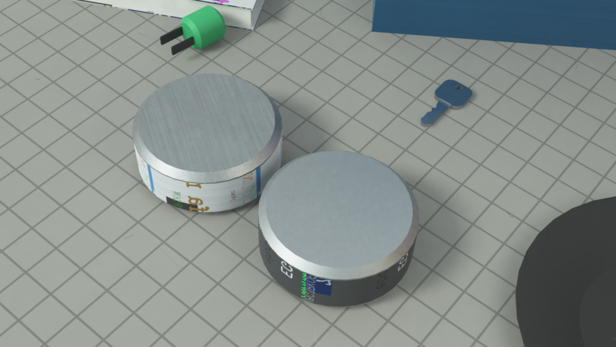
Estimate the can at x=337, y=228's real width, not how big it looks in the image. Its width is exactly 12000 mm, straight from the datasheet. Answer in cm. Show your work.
12000 mm can't be right, so I'll go by the picture.
Depth ≈ 42.6 cm
Edge pixels: (258, 225), (417, 232)
Apparent span = sqrt((417 - 258)^2 + (232 - 225)^2) = 159 px
Focal length ≈ 830 px
Actual span = depth * apparent span / focal length = 42.6 * 159 / 830 = 8.2 cm
